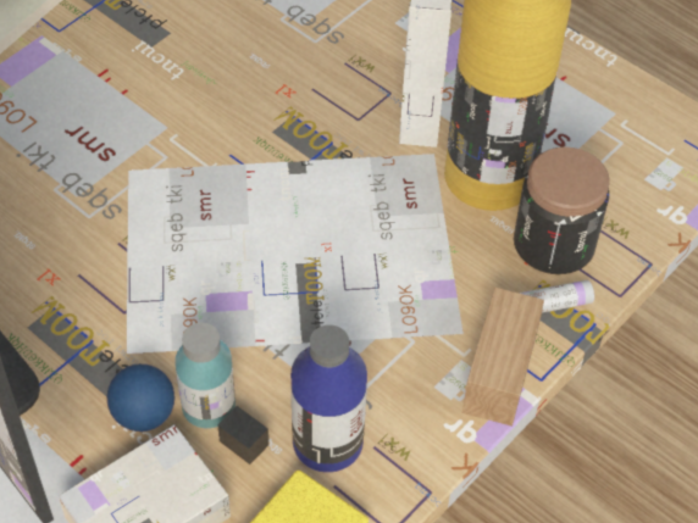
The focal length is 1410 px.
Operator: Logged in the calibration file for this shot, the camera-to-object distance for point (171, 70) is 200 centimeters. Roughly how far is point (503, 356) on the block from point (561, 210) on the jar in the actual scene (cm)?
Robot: 19.5 centimeters
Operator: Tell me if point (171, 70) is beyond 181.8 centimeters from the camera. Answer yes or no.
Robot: yes
